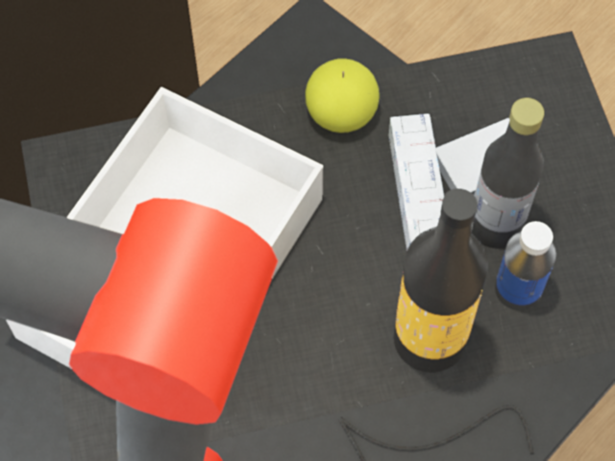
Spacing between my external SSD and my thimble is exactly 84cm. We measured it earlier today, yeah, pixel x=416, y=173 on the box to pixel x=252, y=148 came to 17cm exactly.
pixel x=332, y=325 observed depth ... 129cm
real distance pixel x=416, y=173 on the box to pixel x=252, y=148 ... 17cm
